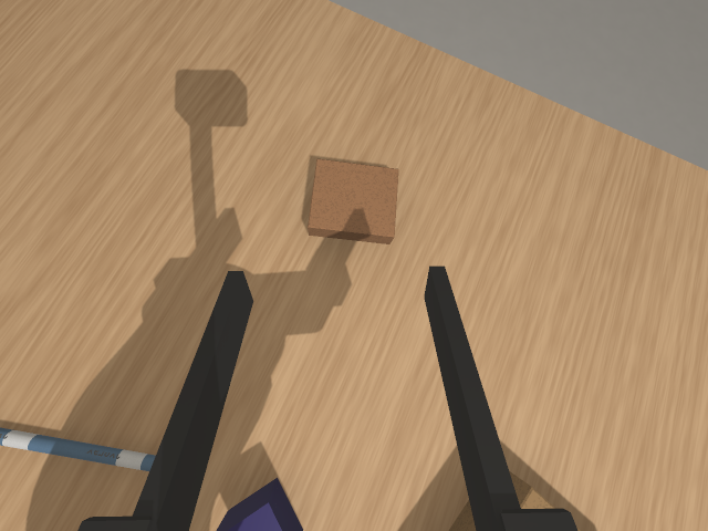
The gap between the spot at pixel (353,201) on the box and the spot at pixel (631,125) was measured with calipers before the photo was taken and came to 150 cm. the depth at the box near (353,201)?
The depth is 25 cm.
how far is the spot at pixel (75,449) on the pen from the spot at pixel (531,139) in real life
Straight line: 42.2 cm.
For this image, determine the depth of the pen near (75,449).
The depth is 20.8 cm.
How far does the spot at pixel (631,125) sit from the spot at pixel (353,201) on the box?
I'll go with the given 150 cm.
